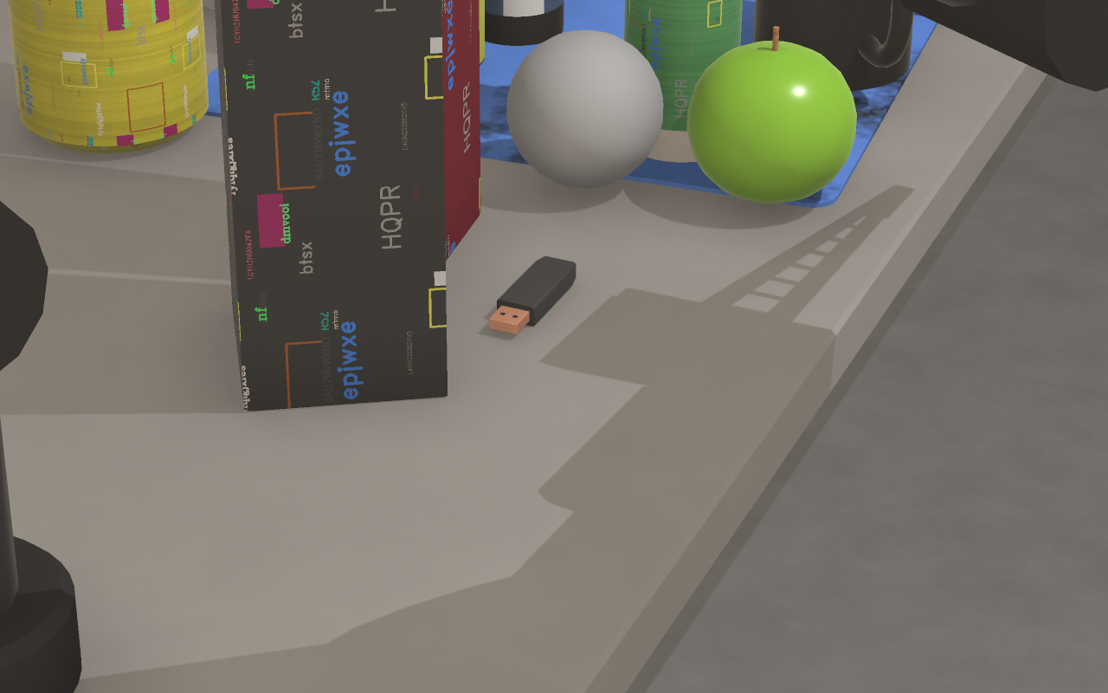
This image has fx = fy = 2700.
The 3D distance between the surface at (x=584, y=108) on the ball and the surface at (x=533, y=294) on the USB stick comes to 9.9 centimeters.
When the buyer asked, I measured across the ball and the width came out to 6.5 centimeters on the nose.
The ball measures 6.5 centimeters across.
